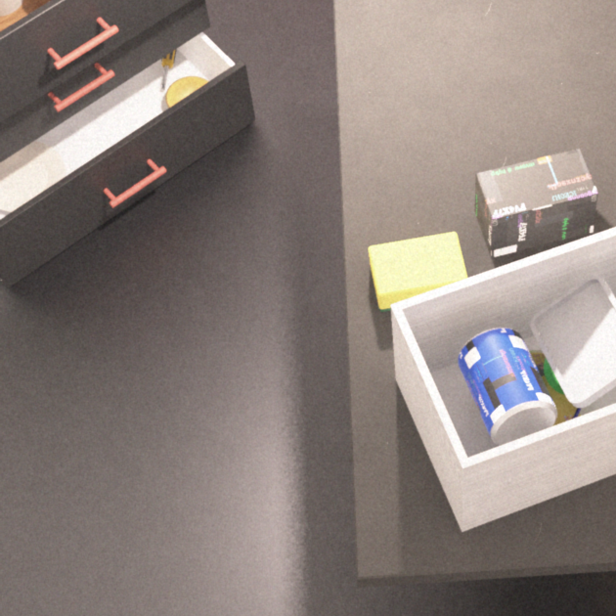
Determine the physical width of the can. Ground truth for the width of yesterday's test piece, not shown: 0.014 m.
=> 0.07 m
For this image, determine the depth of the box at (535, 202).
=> 1.85 m
